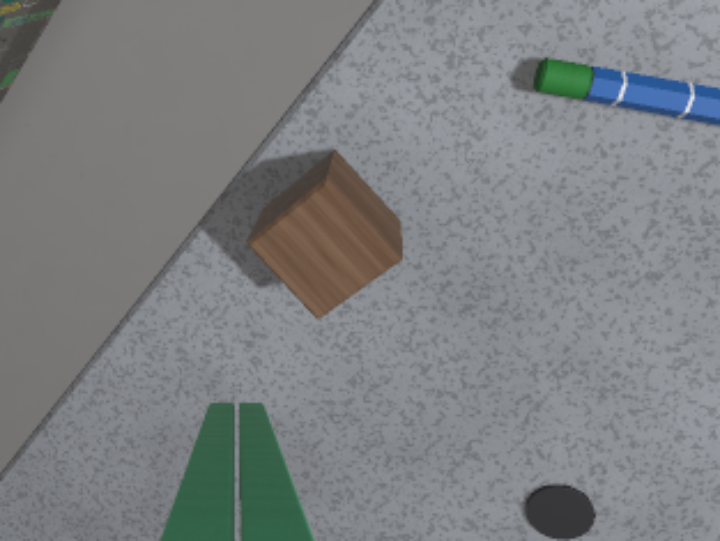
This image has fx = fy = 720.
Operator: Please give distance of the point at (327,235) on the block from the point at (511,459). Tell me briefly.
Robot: roughly 125 mm
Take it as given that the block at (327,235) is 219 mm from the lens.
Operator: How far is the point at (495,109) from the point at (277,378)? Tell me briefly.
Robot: Straight line: 127 mm.
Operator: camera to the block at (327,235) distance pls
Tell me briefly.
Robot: Based on your figure, 219 mm.
